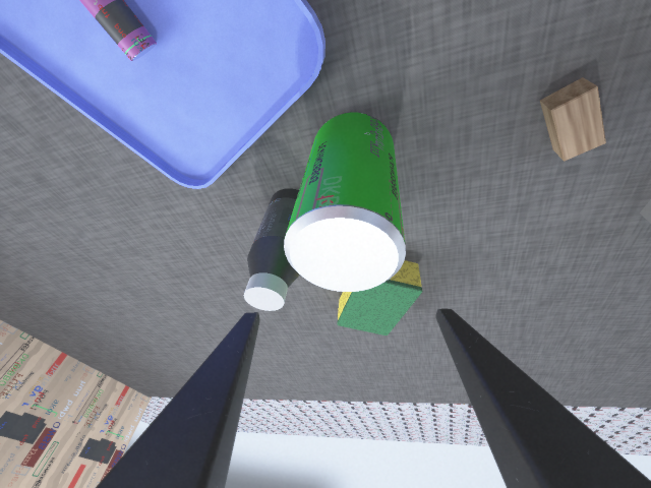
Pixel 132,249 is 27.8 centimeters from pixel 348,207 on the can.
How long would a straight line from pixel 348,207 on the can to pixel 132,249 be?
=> I get 27.8 centimeters.
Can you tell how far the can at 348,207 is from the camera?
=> The camera is 11 centimeters from the can at 348,207.
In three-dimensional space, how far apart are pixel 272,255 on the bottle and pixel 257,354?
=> It comes to 32.1 centimeters.
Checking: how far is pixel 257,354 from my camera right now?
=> The depth is 44.5 centimeters.
